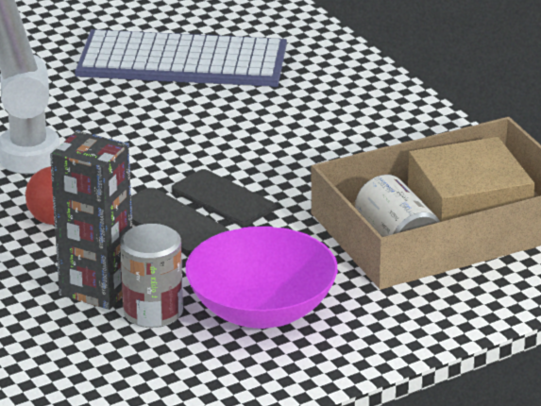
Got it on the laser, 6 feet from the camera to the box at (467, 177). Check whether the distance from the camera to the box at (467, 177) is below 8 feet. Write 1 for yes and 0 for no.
1
